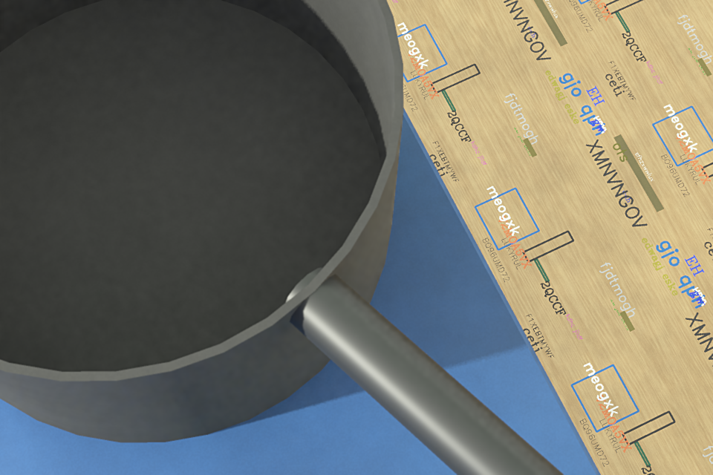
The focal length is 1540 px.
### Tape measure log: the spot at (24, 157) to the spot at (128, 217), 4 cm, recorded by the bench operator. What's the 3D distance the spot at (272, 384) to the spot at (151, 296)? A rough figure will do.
6 cm

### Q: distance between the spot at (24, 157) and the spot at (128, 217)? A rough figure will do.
4 cm

